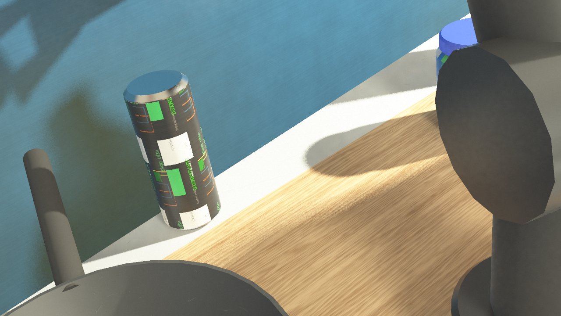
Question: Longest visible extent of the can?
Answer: 5.5 inches, roughly.

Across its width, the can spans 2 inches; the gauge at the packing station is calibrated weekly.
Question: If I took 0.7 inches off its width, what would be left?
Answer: Going by the figure you gave, it's 1.3 inches.

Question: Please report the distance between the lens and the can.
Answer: Depth: 19.2 inches.

